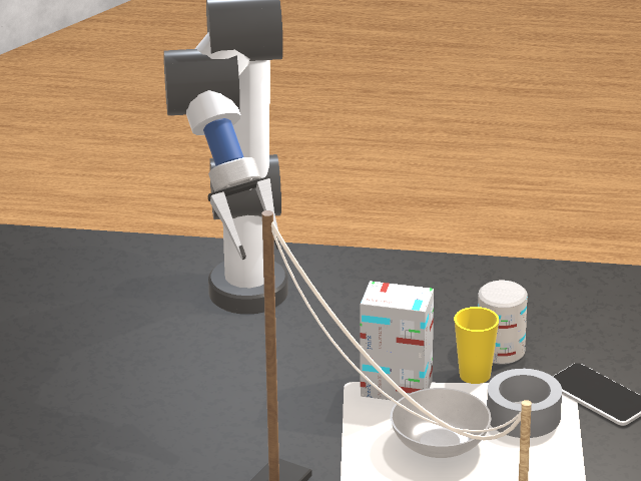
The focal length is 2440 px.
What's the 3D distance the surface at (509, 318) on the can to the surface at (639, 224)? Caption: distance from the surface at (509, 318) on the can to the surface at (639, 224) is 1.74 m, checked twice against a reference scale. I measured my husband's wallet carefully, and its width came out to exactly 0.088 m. 1.74 m.
